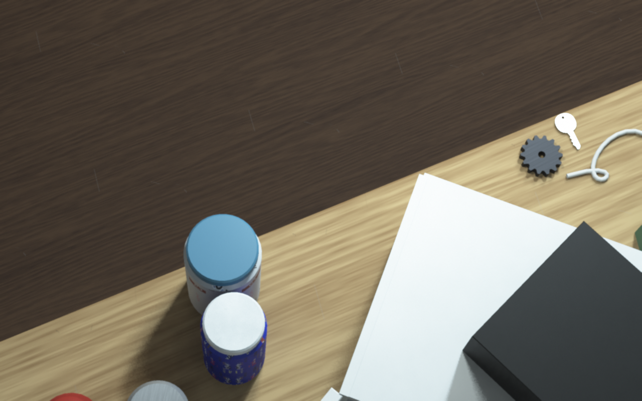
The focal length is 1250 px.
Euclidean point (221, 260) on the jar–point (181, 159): 109.4 centimetres
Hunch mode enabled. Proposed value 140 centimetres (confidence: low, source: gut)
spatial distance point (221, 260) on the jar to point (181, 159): 109.4 centimetres
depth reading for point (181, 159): 236.5 centimetres
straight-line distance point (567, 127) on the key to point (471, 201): 29.7 centimetres
